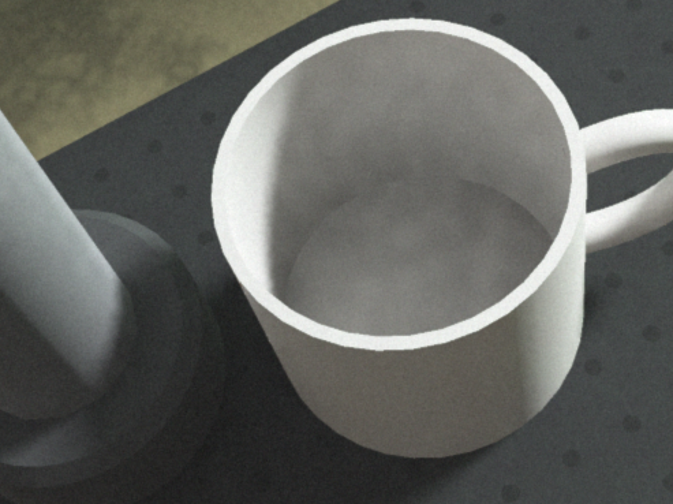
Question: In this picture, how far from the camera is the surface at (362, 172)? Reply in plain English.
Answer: Relative to the camera, the surface at (362, 172) sits at a depth of 374 mm.

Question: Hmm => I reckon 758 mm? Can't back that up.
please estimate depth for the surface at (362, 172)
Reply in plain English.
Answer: The surface at (362, 172) sits 374 mm from the camera.

